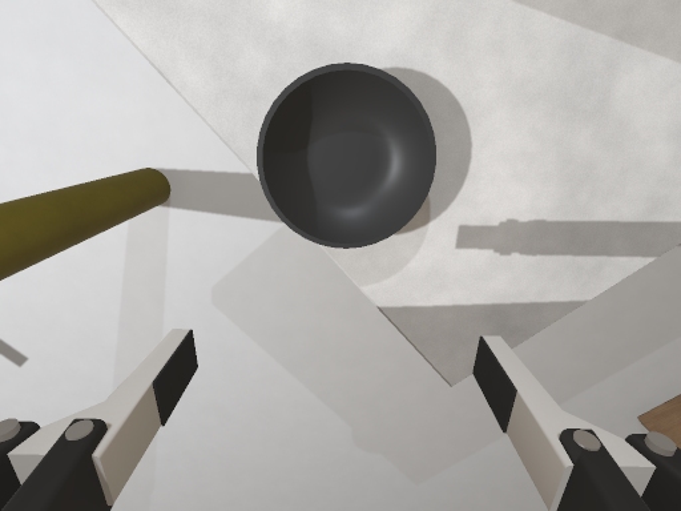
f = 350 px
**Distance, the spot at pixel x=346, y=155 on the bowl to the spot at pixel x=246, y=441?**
1.187 metres

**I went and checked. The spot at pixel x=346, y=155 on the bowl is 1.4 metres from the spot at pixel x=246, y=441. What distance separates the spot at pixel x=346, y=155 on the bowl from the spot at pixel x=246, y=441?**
1.4 metres

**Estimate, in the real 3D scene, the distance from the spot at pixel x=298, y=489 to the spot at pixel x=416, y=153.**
1.609 metres

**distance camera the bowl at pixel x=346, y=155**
0.234 metres

